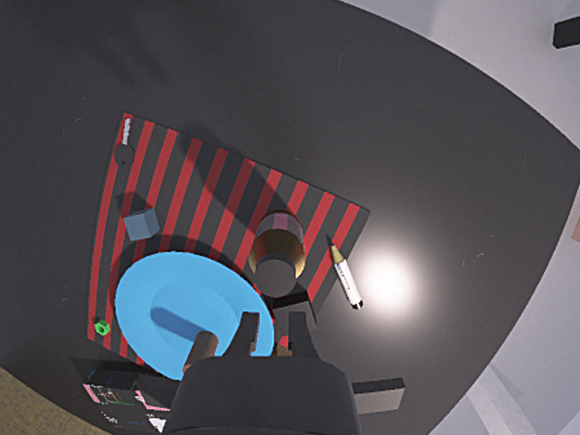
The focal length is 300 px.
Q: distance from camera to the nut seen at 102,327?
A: 35.4 cm.
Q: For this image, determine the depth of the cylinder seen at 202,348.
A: 31.3 cm.
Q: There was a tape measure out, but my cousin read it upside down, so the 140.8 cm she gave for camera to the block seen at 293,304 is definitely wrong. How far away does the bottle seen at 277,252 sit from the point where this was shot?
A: 21.5 cm.
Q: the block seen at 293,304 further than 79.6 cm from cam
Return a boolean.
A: False
